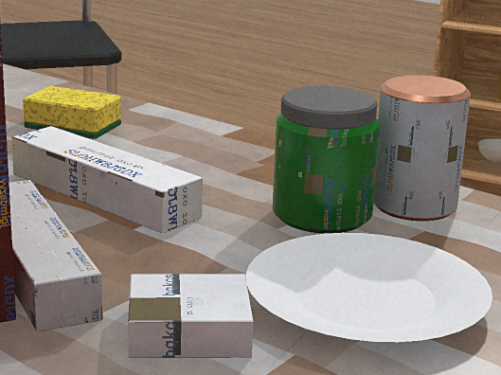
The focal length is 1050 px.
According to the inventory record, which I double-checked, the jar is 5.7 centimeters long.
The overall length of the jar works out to 5.7 centimeters.
